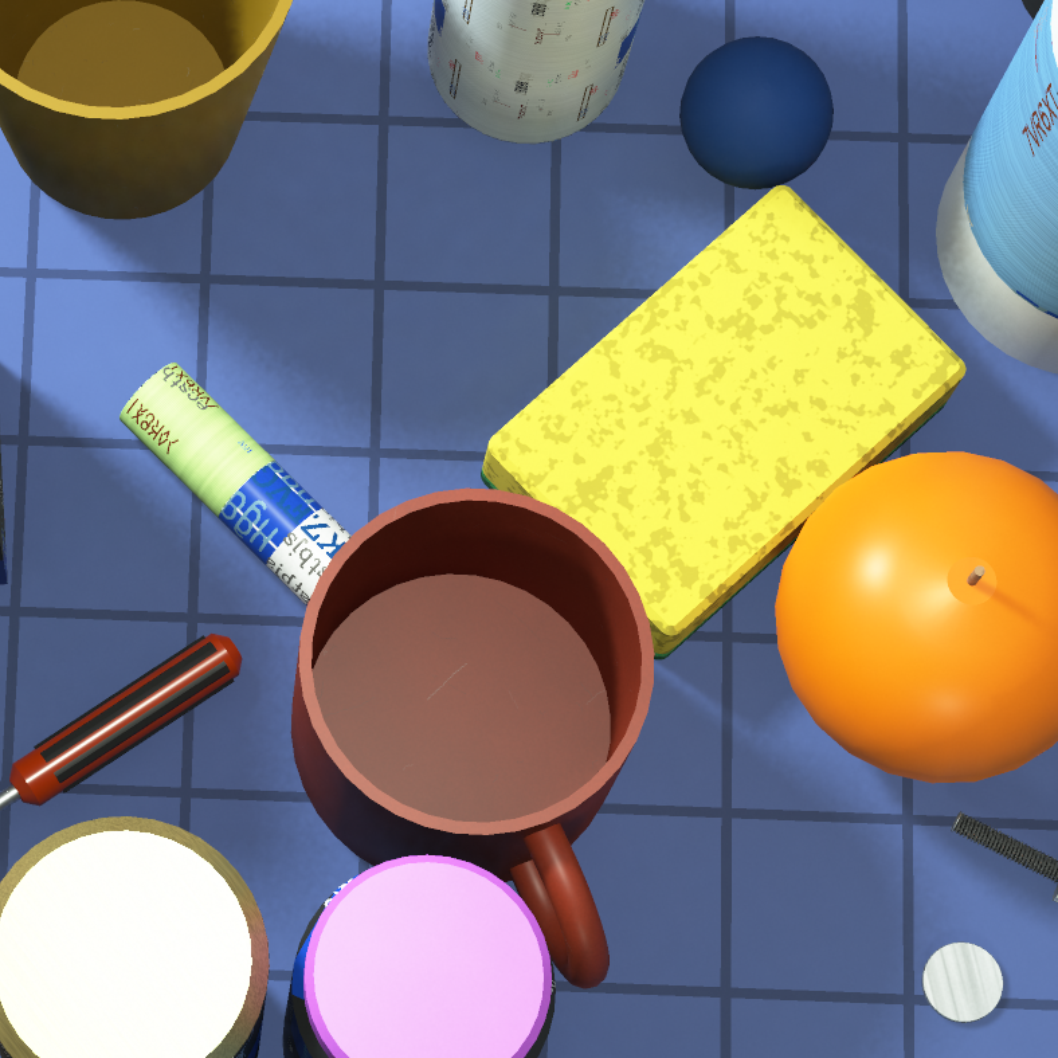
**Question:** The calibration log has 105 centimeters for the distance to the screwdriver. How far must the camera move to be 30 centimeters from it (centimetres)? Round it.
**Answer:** 75 centimeters

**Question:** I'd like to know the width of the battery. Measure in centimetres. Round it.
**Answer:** approximately 2 centimeters

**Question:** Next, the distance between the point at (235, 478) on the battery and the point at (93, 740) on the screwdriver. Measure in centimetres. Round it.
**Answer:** approximately 8 centimeters

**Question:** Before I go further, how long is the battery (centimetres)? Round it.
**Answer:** approximately 7 centimeters

